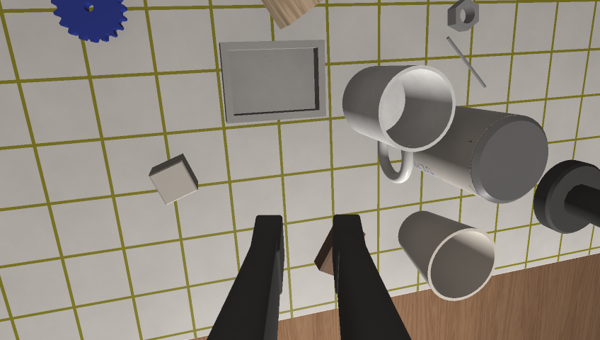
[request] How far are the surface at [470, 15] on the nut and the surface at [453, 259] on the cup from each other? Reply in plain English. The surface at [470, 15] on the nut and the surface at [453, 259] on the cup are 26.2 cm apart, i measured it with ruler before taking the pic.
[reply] I get 26.2 cm.
